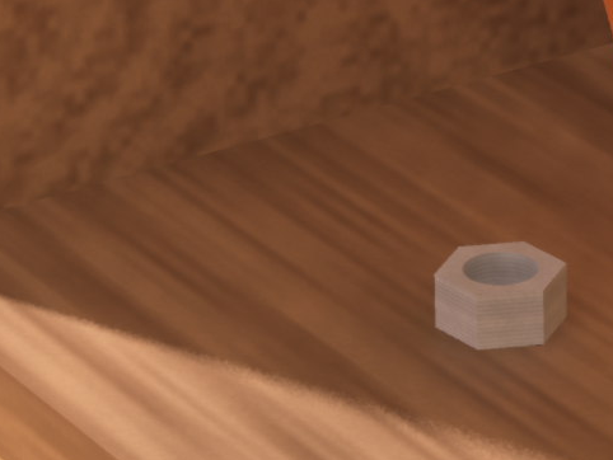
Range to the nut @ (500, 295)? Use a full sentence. The distance from the camera to the nut @ (500, 295) is 65 centimetres.
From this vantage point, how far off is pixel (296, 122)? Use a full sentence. The distance from the camera to pixel (296, 122) is 72.3 centimetres.
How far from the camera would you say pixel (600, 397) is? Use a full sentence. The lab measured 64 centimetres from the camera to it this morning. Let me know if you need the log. The camera is separated from pixel (600, 397) by 64 centimetres.
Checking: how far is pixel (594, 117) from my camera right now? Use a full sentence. Measured from the camera, pixel (594, 117) is 72.4 centimetres away.
